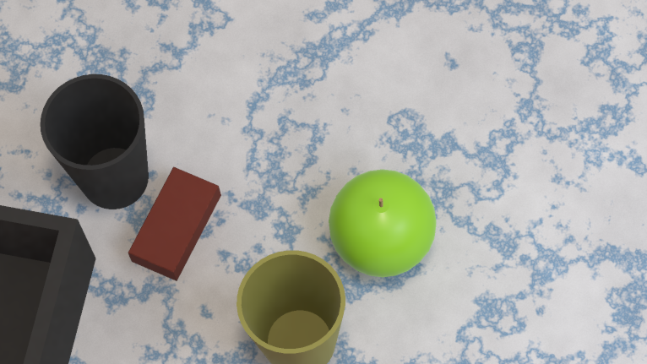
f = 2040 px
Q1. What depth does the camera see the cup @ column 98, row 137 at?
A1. 1.39 m.

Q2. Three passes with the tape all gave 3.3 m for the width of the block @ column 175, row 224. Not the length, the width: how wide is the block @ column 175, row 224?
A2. I think there's been a mix-up: it looks like 0.04 m, not 3.3 m.

